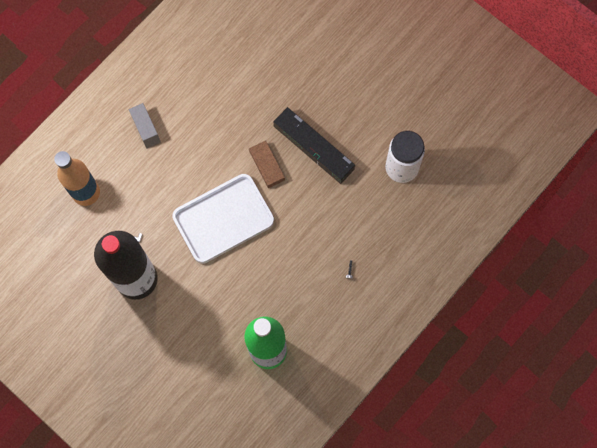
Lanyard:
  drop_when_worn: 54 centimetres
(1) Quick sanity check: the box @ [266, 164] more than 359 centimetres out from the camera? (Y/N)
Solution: N
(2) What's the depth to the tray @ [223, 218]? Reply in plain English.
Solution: Looks like 234 centimetres.
